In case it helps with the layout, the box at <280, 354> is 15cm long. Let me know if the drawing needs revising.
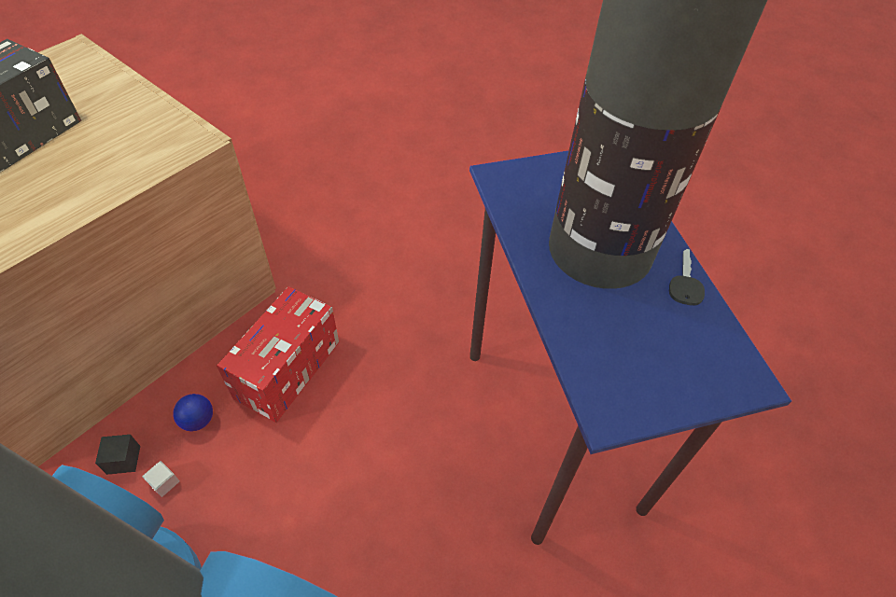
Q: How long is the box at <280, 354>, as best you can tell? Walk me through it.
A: True span = 15.0 cm (given)
So the length is 15.0 cm.
